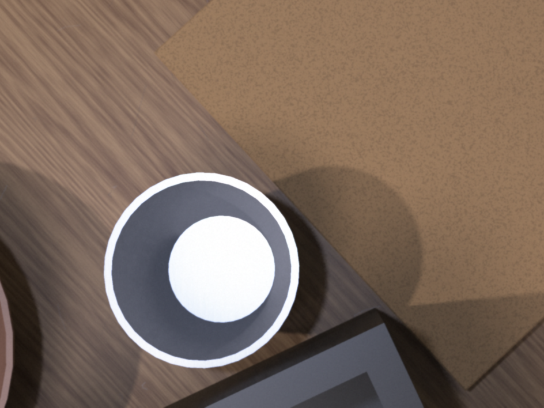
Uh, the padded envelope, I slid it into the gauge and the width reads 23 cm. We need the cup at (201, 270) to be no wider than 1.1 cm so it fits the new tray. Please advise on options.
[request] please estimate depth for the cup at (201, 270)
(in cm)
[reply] 65.7
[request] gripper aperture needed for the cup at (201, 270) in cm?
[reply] 8.4
